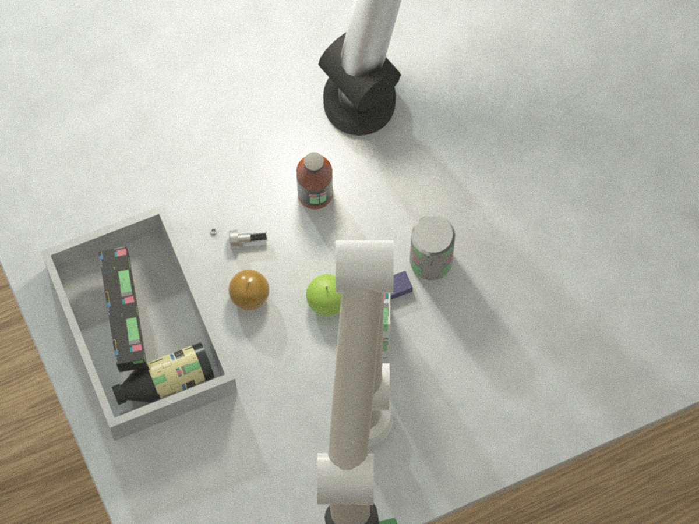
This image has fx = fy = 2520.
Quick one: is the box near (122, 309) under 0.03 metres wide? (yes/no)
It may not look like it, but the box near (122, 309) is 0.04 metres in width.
No

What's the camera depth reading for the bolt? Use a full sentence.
The z-distance from the camera to the bolt is 3.43 metres.

